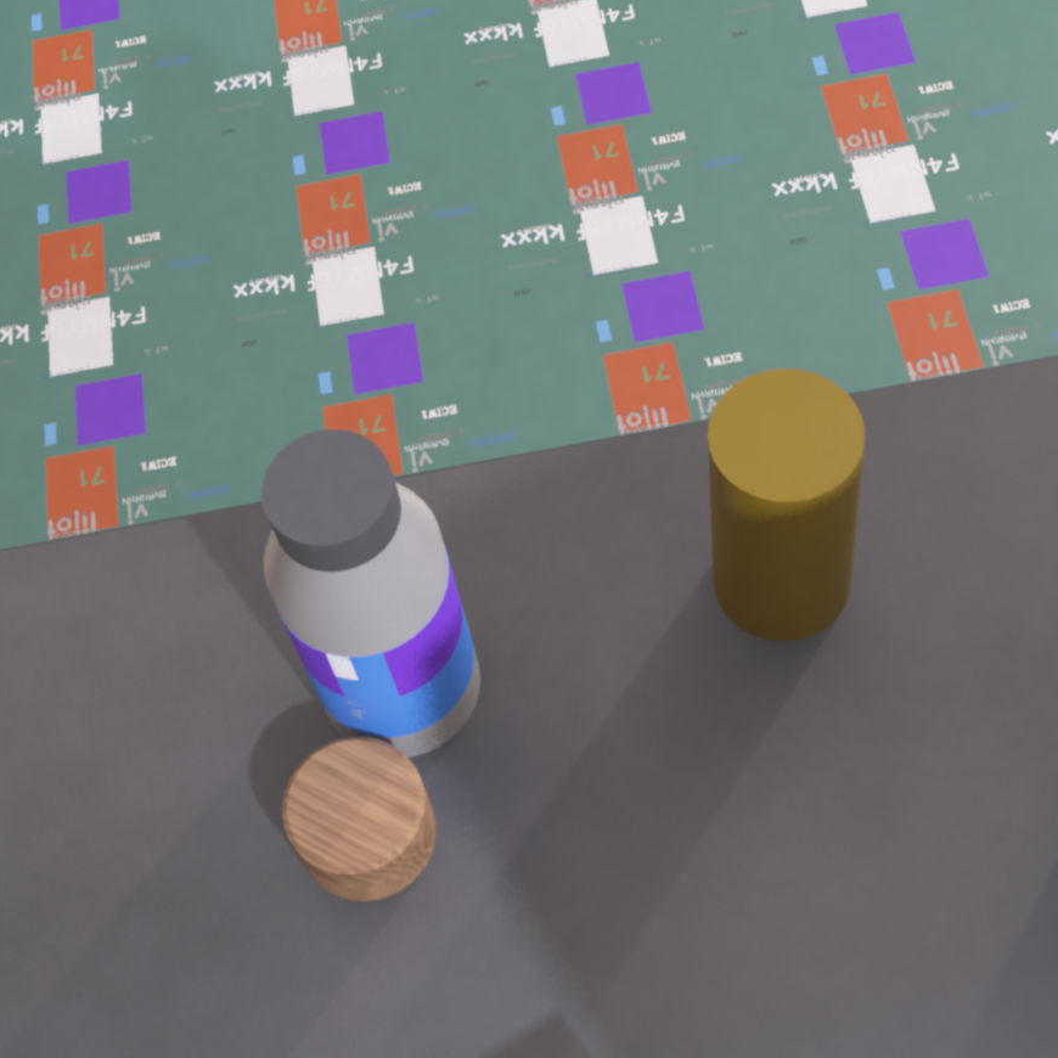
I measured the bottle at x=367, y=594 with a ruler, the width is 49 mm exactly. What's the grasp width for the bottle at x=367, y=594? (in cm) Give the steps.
Real size = 4.9 cm (from the question)
No estimate is needed, so the answer is 4.9 cm.
